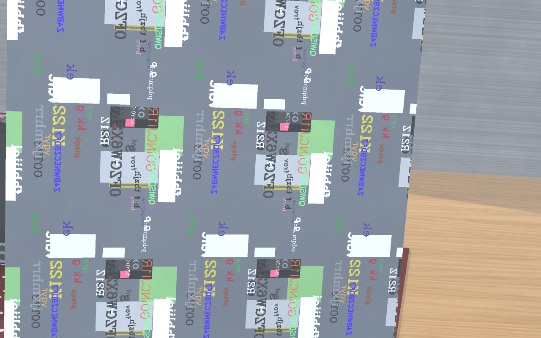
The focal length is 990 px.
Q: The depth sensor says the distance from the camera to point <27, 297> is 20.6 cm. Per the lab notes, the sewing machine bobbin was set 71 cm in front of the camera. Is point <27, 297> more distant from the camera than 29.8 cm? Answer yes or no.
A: no
